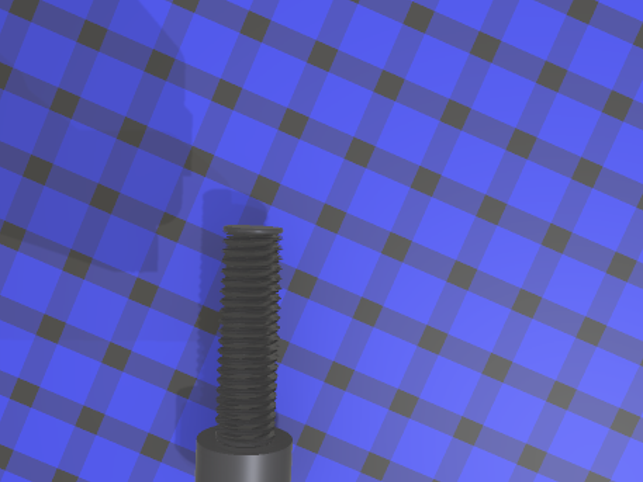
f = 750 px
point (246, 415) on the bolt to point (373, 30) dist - 5.2 inches.
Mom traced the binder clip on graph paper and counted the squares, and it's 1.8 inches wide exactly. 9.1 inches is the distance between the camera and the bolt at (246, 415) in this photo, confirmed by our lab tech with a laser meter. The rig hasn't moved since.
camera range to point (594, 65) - 9.8 inches.
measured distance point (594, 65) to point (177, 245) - 5.9 inches.
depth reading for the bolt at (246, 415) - 9.1 inches.
